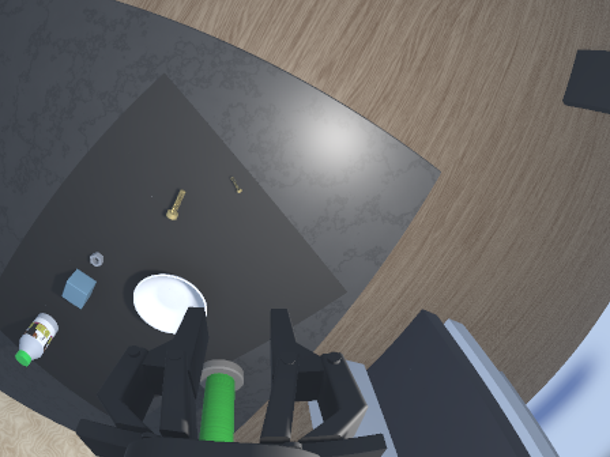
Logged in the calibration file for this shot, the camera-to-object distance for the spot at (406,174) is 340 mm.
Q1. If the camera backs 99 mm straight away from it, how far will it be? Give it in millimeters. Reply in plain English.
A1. Going by the figure you gave, it's 439 mm.

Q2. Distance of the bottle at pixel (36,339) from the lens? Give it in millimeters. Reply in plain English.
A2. 291 mm.

